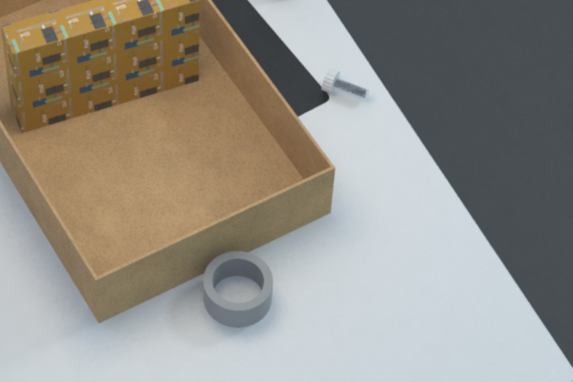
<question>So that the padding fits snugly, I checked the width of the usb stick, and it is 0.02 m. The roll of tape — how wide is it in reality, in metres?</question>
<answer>0.1 m</answer>
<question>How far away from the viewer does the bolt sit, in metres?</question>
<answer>3.03 m</answer>
